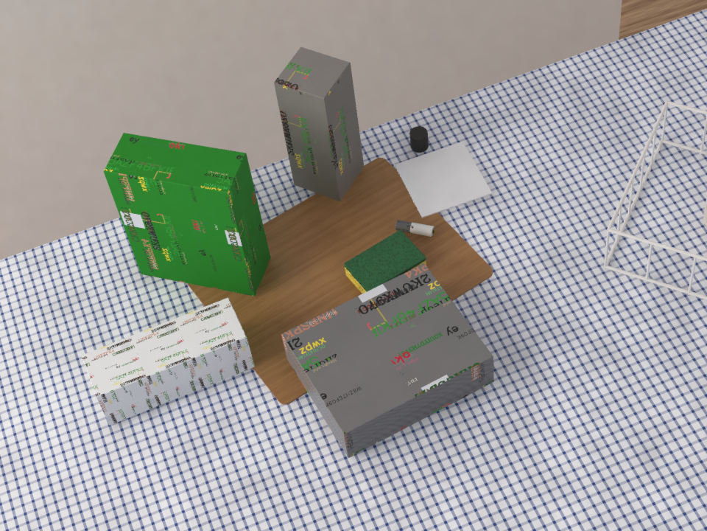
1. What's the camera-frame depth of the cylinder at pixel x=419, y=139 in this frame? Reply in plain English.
Roughly 6.1 feet.
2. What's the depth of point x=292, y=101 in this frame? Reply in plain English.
Maybe 5.7 feet.
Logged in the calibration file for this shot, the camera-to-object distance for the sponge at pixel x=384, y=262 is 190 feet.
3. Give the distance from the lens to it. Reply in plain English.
It looks closer to 5.7 feet, so I'd double-check that 190 feet.
